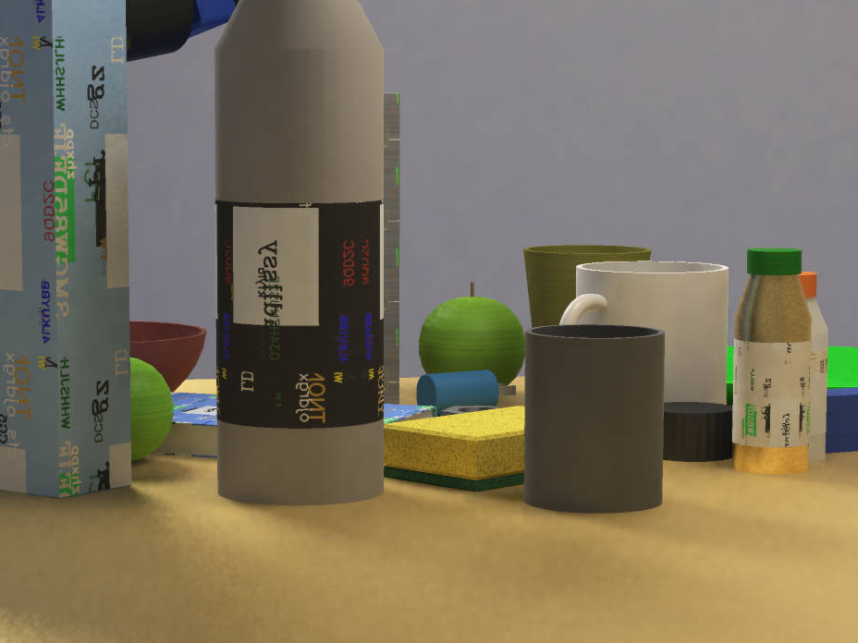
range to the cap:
1.49 m
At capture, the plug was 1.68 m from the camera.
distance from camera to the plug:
1.68 m
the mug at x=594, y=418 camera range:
1.32 m
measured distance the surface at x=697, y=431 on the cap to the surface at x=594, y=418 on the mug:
0.19 m
